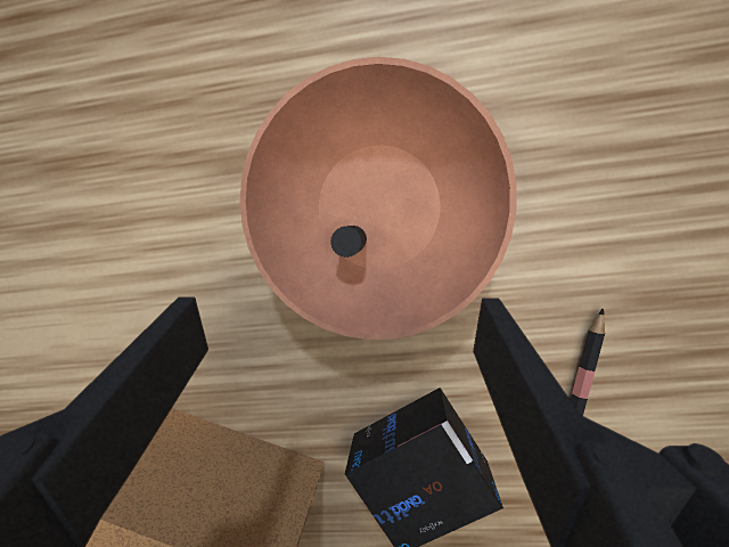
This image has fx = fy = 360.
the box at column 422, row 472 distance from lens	0.195 m
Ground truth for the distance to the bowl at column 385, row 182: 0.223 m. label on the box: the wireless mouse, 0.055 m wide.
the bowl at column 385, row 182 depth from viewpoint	0.223 m
